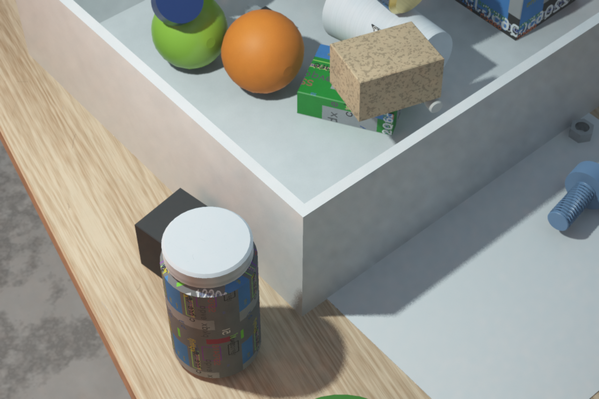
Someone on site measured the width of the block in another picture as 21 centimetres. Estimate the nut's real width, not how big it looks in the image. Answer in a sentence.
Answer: That'd be about 1.9 centimetres.
